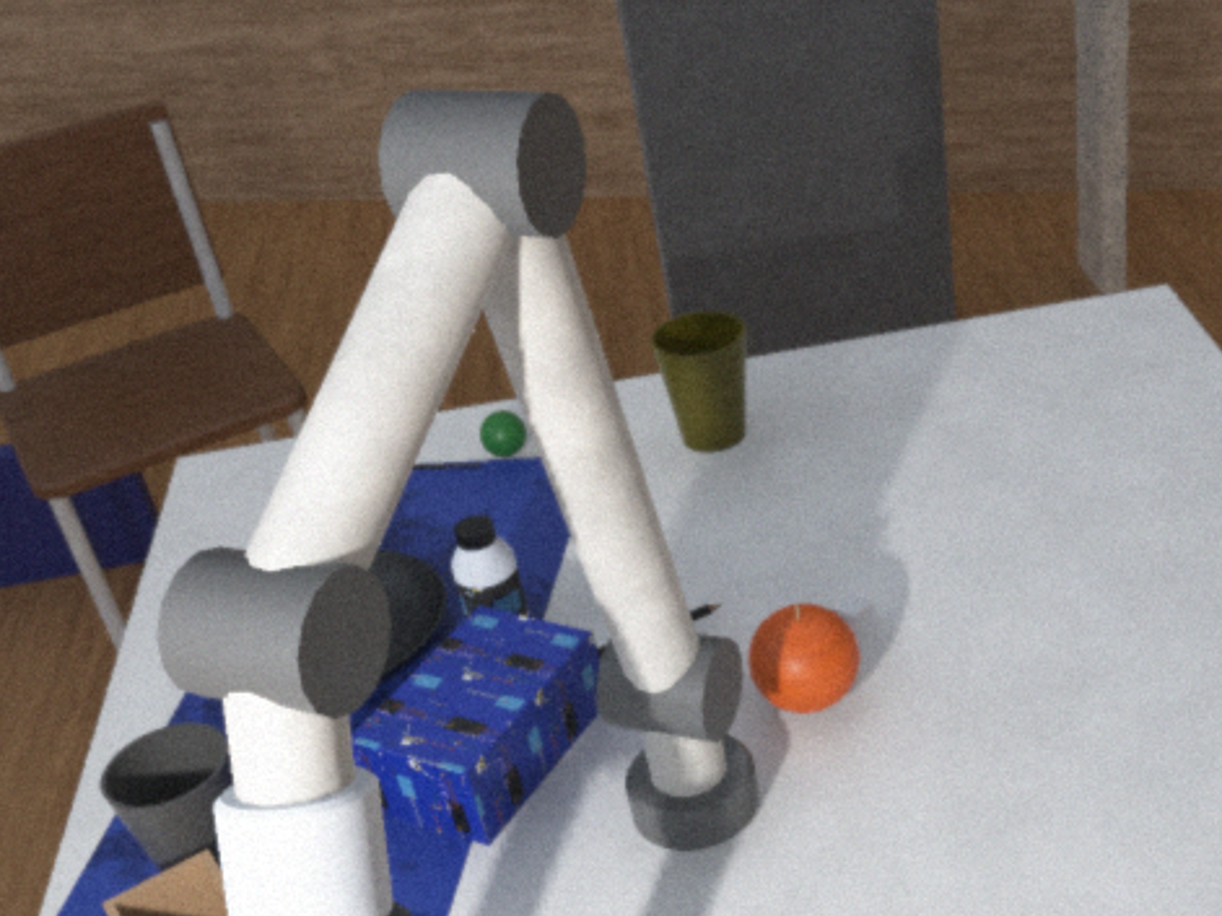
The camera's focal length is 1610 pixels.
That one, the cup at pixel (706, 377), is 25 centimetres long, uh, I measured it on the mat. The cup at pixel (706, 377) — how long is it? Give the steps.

Actual span ≈ 25.0 cm (as stated)
There's nothing to calculate: the length is 25.0 cm.
